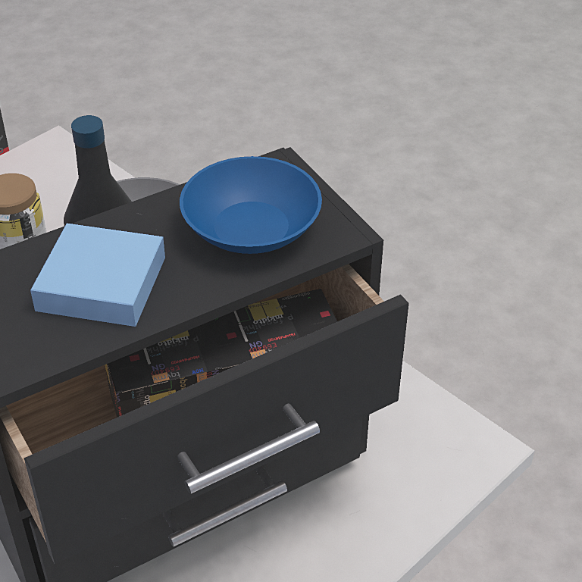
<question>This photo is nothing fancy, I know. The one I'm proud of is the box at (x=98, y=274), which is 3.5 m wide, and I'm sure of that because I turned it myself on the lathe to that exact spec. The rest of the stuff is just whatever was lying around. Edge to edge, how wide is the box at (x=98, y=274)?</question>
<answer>3.5 m can't be right. It looks like about 3.5 inches.</answer>
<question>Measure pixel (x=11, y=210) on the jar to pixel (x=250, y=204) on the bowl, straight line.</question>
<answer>Approximately 15.9 inches.</answer>
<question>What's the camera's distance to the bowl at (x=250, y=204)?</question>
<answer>Somewhere near 38.6 inches.</answer>
